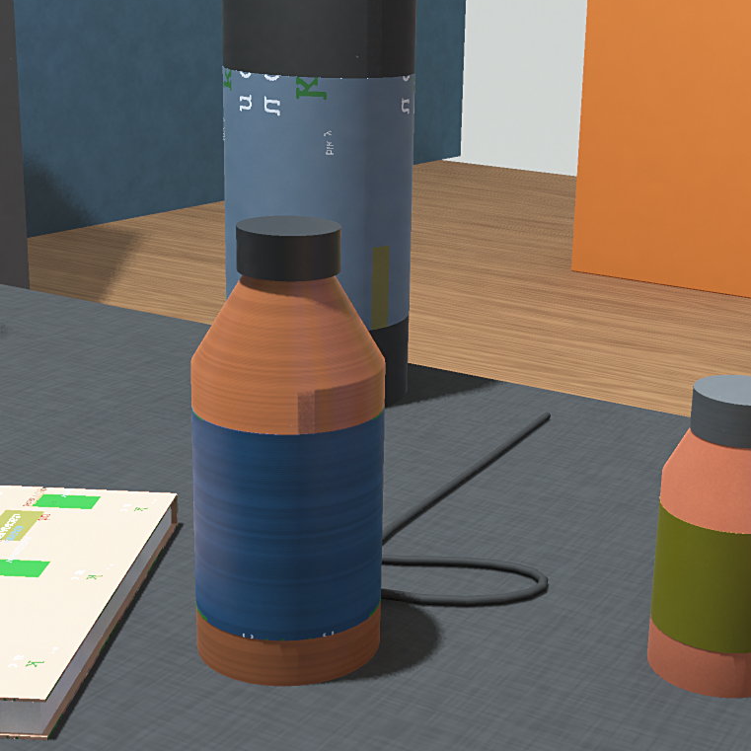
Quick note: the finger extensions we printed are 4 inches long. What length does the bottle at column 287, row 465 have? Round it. It's 5 inches long.
